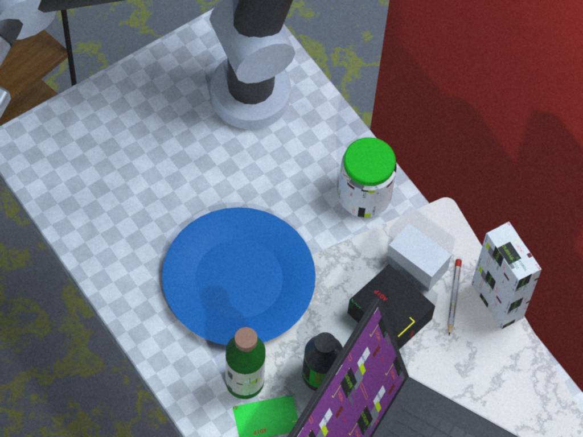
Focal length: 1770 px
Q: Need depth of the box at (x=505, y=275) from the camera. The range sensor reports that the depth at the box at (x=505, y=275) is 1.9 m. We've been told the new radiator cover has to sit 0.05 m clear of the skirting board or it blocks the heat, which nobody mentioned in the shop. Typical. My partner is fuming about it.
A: 1.9 m.
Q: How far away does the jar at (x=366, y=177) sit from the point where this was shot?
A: Approx. 1.97 m.
